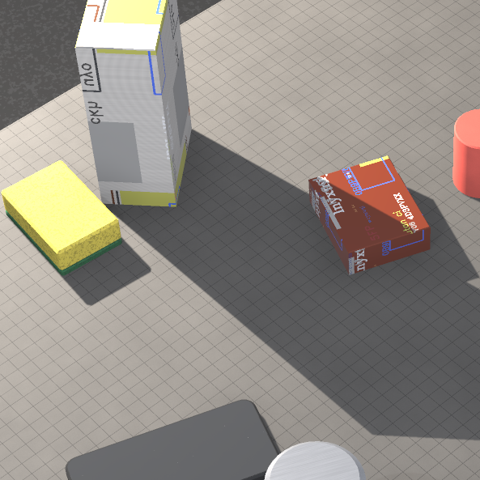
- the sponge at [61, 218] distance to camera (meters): 1.49
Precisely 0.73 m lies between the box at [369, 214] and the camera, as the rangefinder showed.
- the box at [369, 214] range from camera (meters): 0.73
